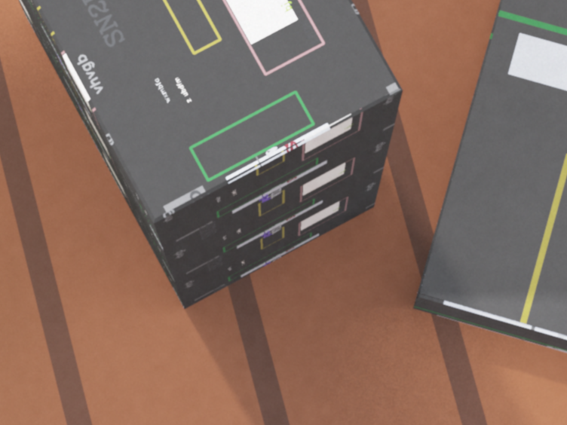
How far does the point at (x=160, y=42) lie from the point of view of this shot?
52 cm.

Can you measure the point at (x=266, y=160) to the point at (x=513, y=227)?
15 cm.

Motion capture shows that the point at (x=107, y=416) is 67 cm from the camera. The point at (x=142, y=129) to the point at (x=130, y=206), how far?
14 cm.

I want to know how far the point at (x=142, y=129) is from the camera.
52 cm.

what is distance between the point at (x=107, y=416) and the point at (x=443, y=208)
12 cm.

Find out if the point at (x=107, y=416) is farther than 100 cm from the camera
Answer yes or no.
No.

